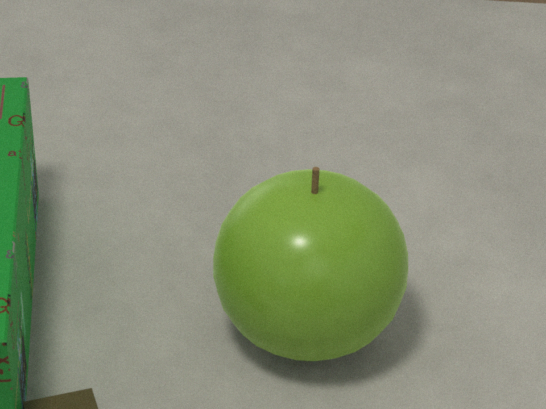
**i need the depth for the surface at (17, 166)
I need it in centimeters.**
50.7 cm from the camera.

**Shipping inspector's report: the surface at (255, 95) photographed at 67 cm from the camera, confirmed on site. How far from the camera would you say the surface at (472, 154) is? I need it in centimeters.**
Depth: 63.4 cm.

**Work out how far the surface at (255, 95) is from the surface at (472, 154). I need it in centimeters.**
It comes to 11.1 cm.

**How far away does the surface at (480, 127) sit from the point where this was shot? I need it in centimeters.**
65.2 cm from the camera.

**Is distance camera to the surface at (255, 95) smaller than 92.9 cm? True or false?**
true

